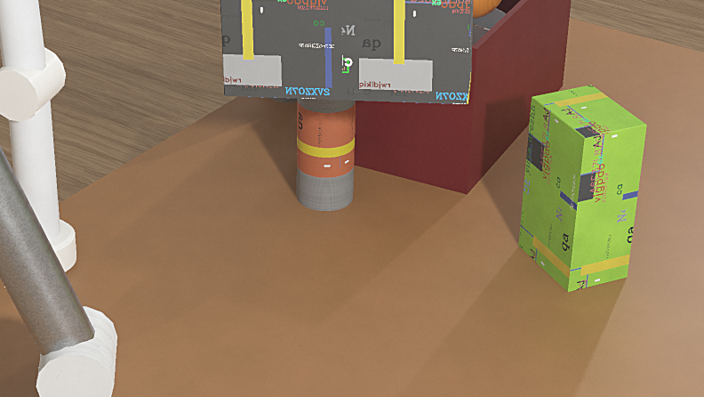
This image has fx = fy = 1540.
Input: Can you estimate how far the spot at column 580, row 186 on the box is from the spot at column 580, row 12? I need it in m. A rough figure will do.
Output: 2.6
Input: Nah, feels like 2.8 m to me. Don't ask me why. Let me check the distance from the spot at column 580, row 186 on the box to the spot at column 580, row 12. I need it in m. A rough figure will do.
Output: 2.6
